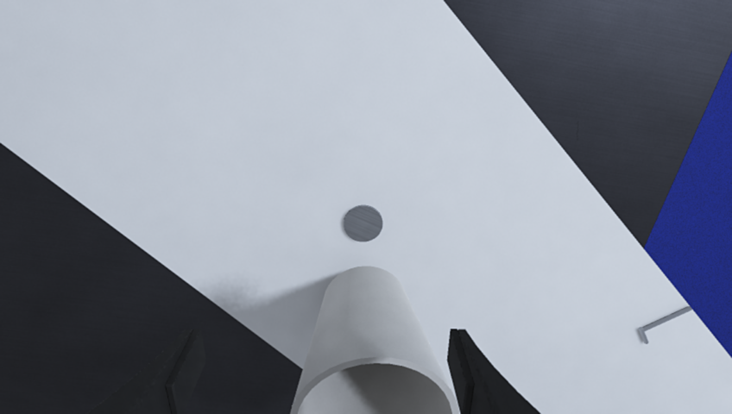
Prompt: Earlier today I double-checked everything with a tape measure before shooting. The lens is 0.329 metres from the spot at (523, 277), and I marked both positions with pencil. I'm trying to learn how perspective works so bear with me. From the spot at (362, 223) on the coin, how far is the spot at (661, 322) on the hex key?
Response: Approximately 0.246 metres.

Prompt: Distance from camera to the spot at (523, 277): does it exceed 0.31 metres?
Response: Yep.

